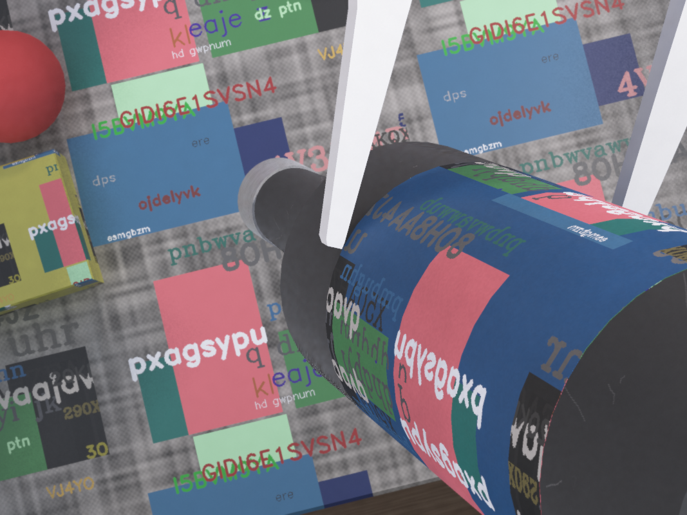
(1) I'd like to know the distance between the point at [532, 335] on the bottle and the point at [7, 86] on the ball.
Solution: About 46.6 cm apart.
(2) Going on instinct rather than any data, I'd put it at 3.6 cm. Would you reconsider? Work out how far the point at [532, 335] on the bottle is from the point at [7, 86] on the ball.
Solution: My estimate is 46.6 cm.
